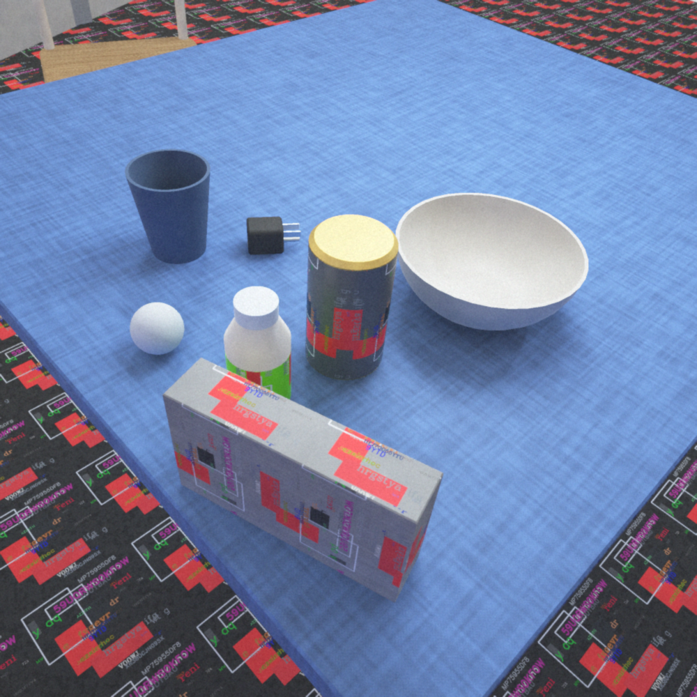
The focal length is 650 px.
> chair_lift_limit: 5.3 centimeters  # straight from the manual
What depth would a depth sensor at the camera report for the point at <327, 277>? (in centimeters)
45.9 centimeters
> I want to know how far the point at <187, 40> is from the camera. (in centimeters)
194.2 centimeters
